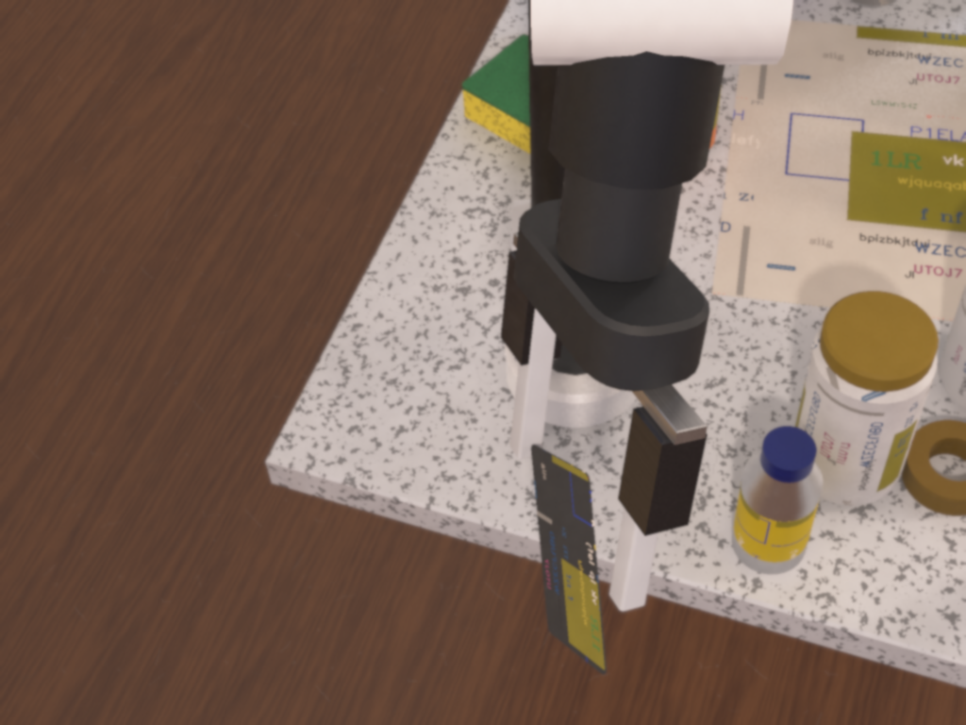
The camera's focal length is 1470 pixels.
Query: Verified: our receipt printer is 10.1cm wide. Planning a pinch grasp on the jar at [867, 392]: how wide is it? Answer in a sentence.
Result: The span of the jar at [867, 392] from edge to edge is 6.8cm.
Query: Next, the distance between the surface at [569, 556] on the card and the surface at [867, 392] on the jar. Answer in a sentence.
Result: Going straight from the surface at [569, 556] on the card to the surface at [867, 392] on the jar covers 28.8cm.
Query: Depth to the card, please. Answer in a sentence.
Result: The distance between the lens and the card is 60.3cm.
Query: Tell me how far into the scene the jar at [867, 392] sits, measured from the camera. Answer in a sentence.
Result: The camera is separated from the jar at [867, 392] by 82cm.
